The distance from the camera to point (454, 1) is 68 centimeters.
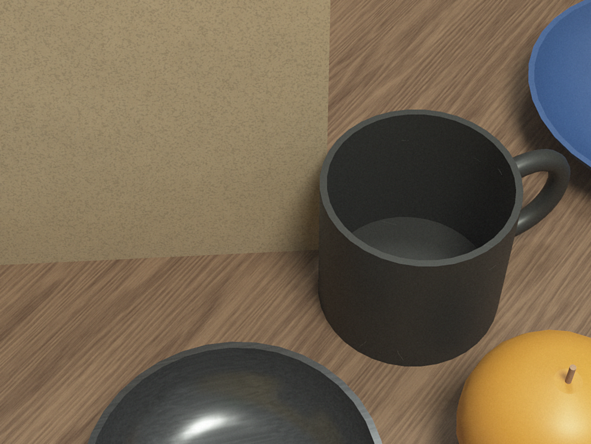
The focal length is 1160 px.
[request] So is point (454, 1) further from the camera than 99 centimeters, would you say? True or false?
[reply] false
